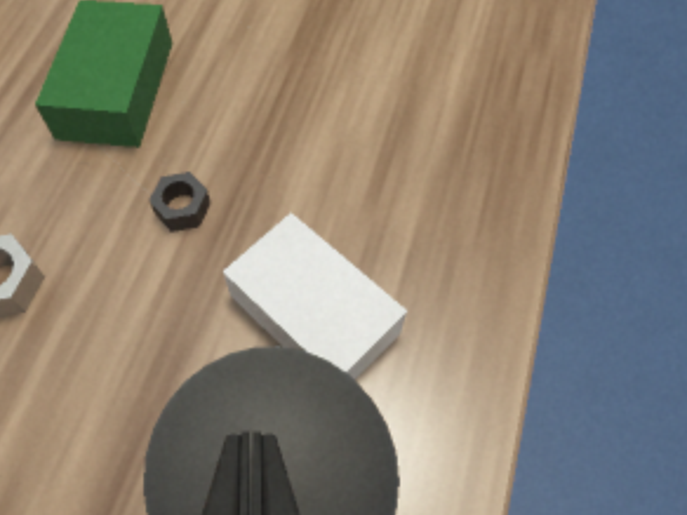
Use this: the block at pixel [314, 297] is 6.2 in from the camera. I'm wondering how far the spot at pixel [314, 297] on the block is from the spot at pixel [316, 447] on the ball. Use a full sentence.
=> The 3D distance between the spot at pixel [316, 447] on the ball and the spot at pixel [314, 297] on the block comes to 2.1 in.
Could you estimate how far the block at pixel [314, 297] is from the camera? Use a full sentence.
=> In camera coordinates, the block at pixel [314, 297] has a depth of 6.2 in.
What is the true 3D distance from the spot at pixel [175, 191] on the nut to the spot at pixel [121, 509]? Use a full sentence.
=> The direct distance between the spot at pixel [175, 191] on the nut and the spot at pixel [121, 509] works out to 3.3 in.
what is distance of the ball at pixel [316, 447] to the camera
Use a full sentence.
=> Relative to the camera, the ball at pixel [316, 447] sits at a depth of 4.3 in.
